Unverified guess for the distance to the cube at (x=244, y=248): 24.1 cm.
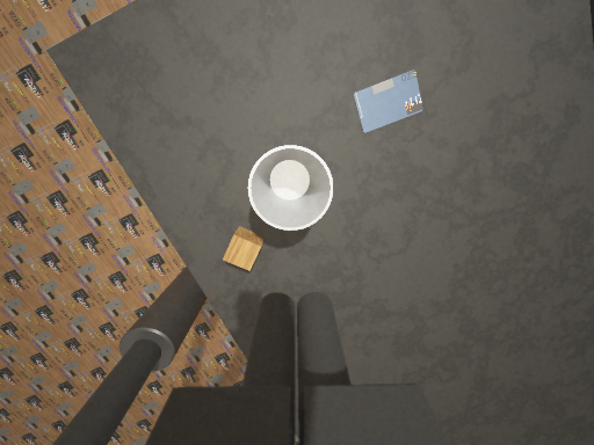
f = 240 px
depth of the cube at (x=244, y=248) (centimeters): 33.4
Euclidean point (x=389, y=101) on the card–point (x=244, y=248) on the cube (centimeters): 28.3
